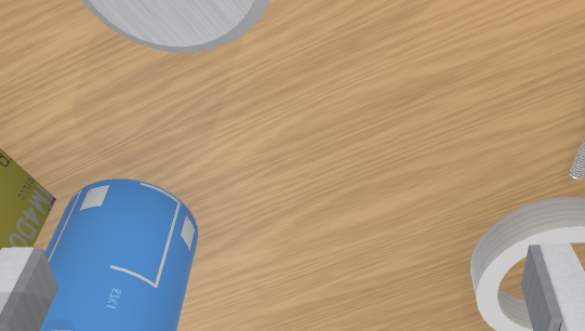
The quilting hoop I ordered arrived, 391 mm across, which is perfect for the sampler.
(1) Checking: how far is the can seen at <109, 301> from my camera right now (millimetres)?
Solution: 318 mm
